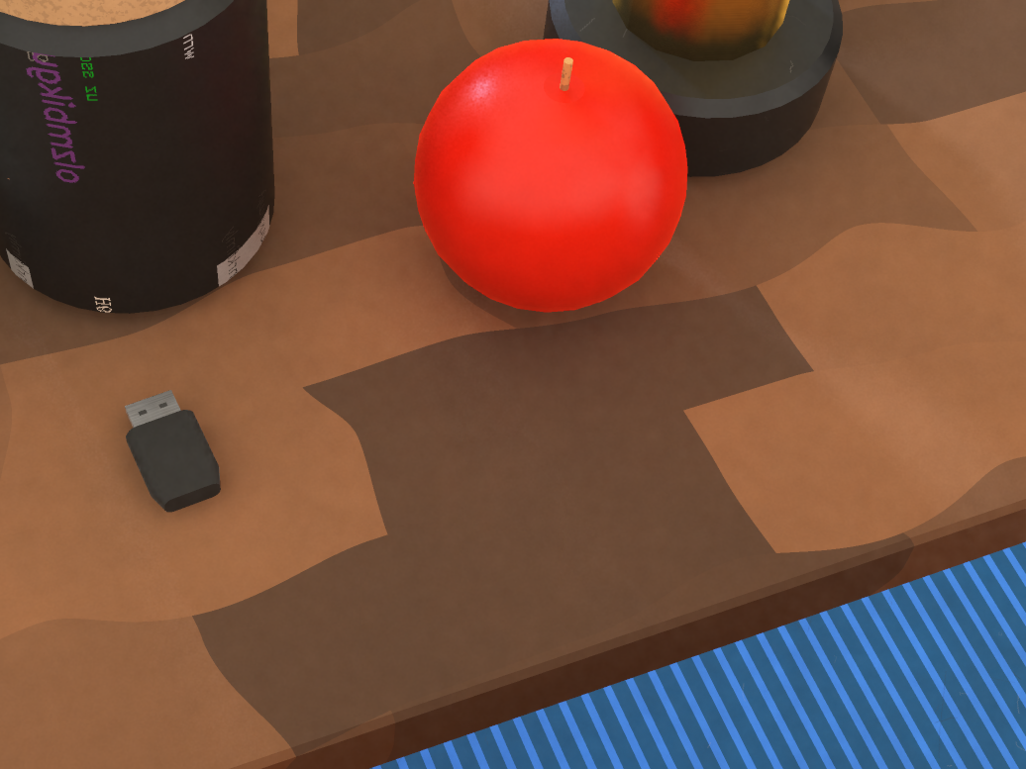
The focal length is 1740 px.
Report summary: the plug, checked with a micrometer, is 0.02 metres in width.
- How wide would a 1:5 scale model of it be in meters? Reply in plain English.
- It works out to 0.004 metres.
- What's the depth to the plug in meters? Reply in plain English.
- The camera is separated from the plug by 0.483 metres.
